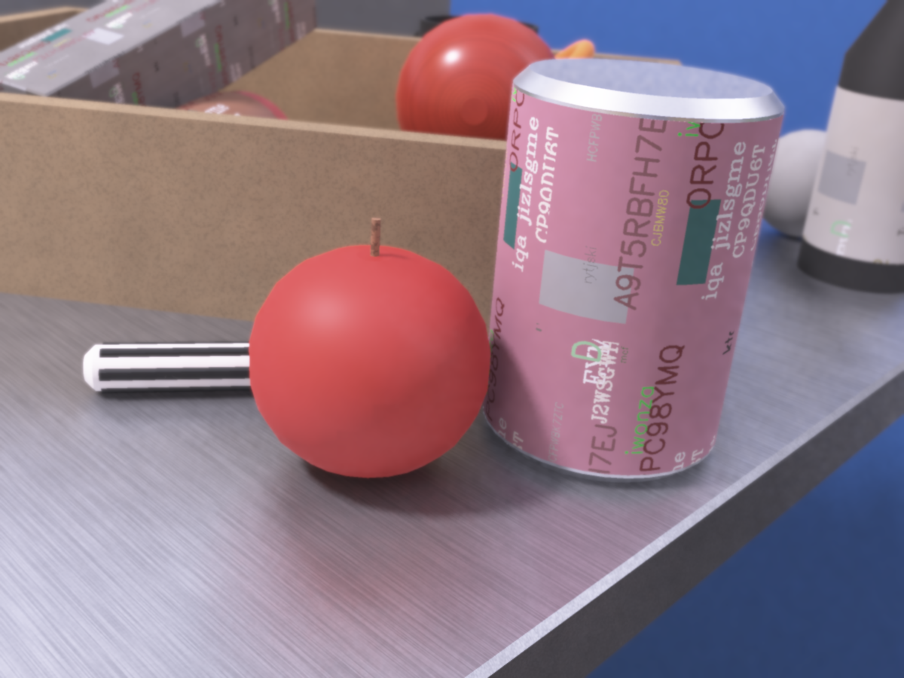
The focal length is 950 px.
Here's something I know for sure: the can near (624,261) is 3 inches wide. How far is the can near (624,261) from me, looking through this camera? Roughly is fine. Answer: 10 inches
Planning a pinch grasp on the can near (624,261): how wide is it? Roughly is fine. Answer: 3 inches
